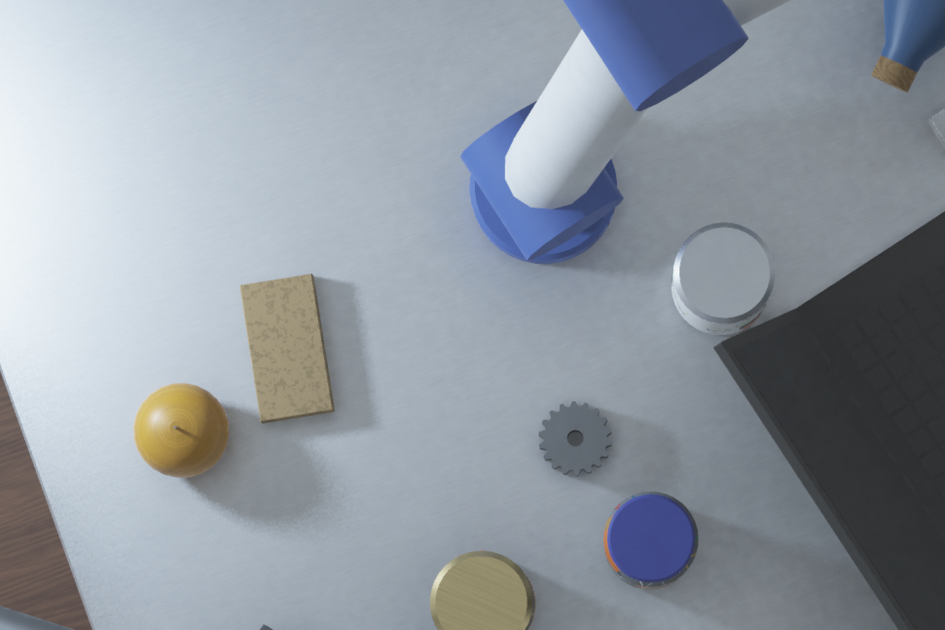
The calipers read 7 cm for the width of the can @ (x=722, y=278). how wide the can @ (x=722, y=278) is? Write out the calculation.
True size ≈ 7.0 cm (from the question)
No estimate is needed, so the answer is 7.0 cm.
